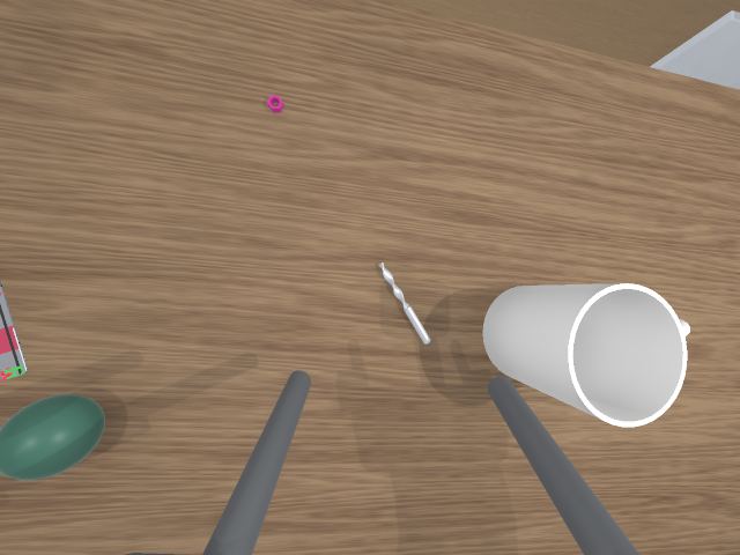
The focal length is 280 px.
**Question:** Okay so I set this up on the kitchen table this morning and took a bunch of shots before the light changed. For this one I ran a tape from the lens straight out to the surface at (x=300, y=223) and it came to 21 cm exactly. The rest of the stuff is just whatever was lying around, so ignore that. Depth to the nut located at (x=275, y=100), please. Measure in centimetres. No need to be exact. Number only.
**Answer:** 21

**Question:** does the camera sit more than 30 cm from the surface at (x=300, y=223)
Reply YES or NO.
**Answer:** NO

